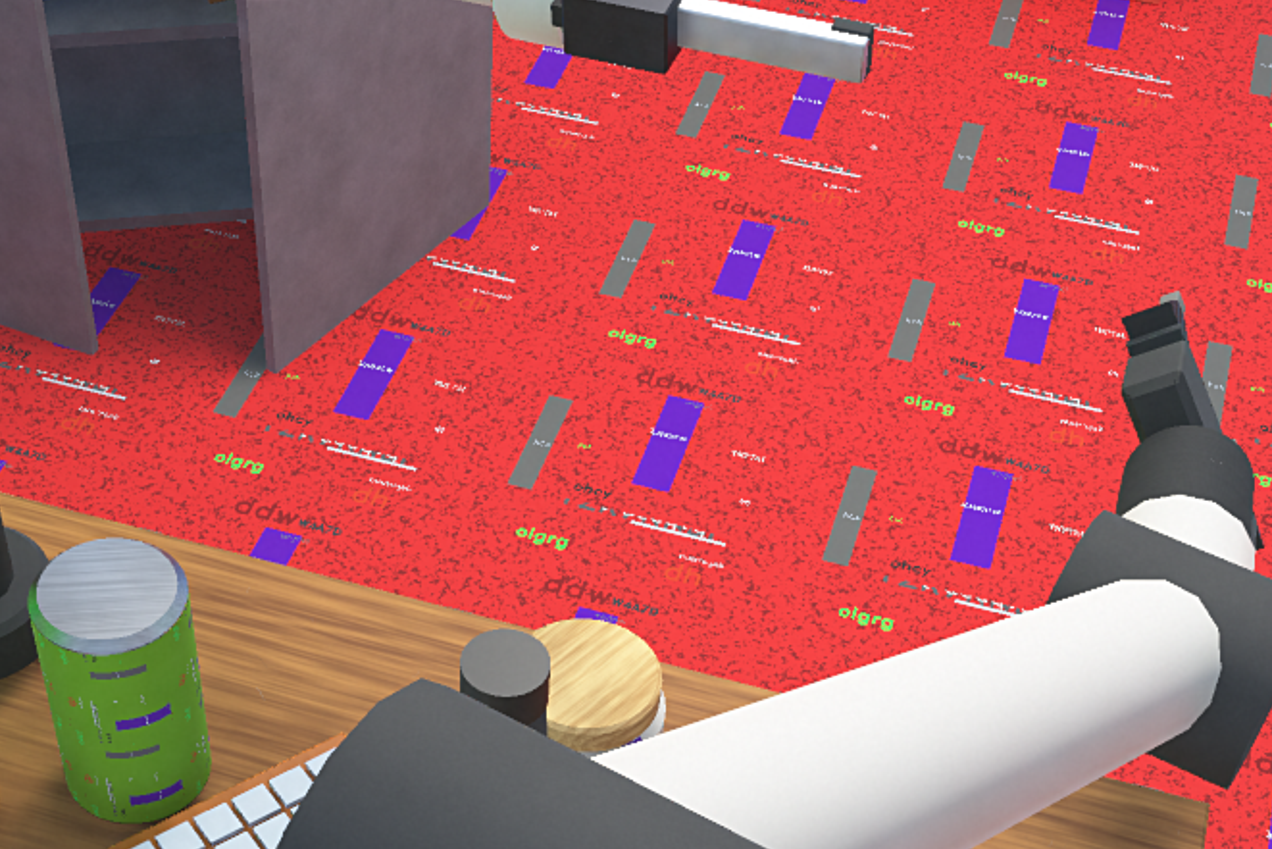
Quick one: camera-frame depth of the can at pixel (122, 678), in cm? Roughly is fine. 84 cm
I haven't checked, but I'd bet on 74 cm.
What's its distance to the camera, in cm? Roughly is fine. 84 cm
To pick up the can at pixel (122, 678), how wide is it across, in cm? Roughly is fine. 6 cm
